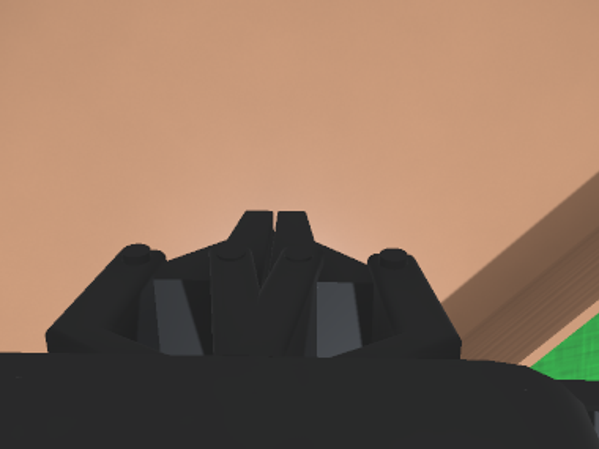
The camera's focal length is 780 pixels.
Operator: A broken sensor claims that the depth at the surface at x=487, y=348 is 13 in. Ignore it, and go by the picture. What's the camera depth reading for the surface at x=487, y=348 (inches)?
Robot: 10 in
